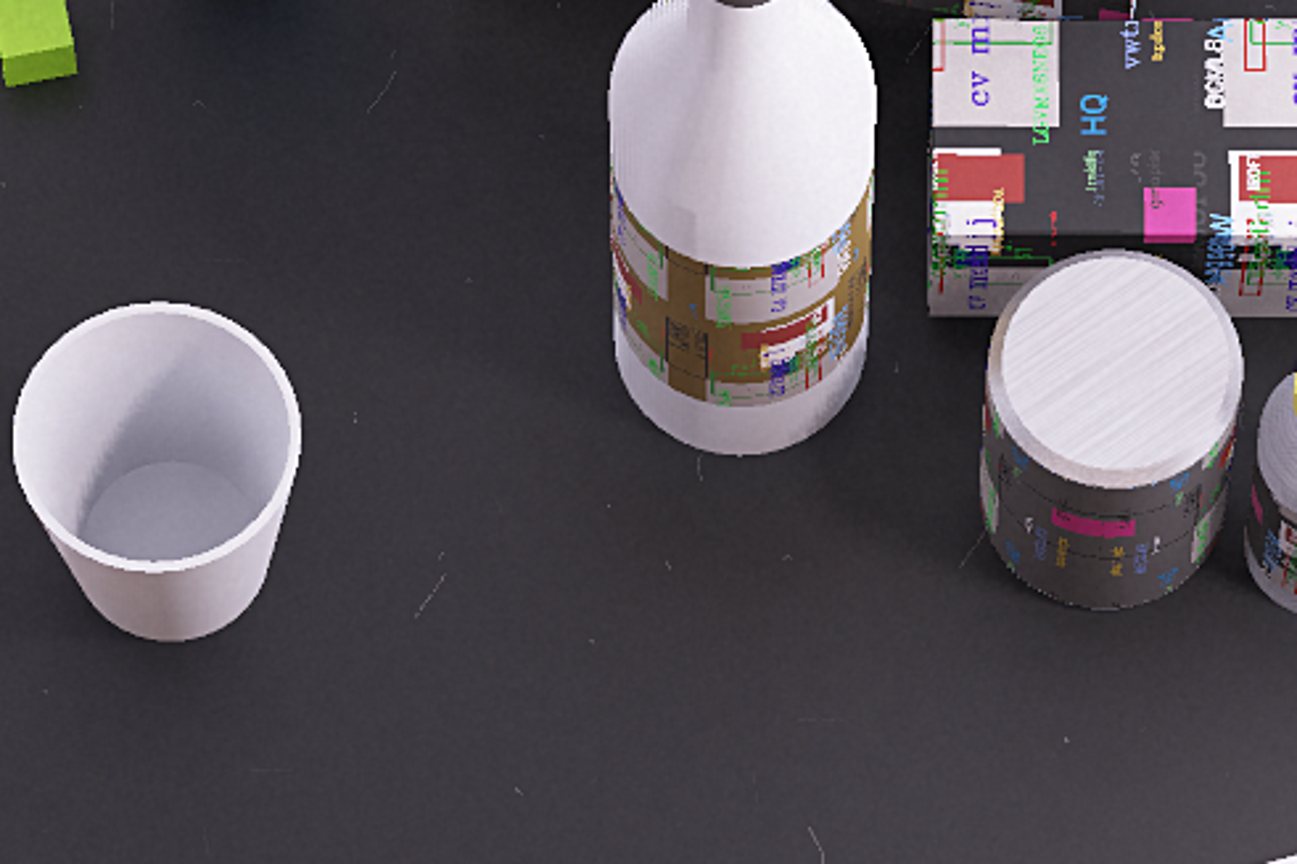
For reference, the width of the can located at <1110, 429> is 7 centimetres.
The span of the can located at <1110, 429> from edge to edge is 7 centimetres.
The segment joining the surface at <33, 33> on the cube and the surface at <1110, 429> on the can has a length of 36 centimetres.
